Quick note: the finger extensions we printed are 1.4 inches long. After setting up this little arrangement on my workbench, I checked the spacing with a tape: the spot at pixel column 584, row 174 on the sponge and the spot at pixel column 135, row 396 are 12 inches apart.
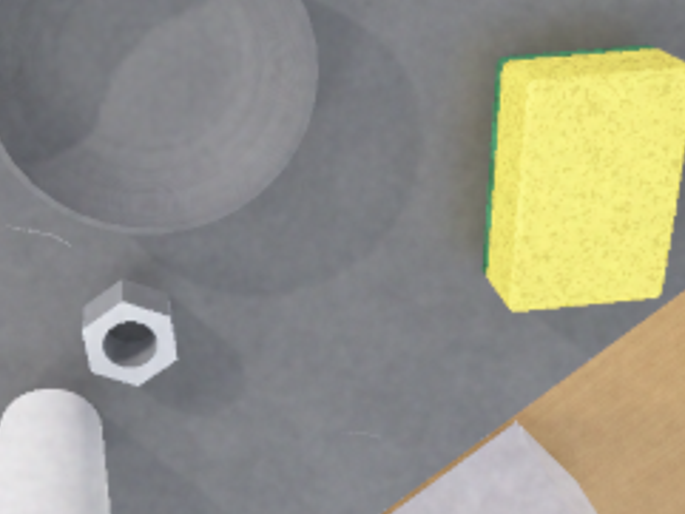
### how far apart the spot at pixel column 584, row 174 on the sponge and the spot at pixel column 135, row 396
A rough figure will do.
12 inches

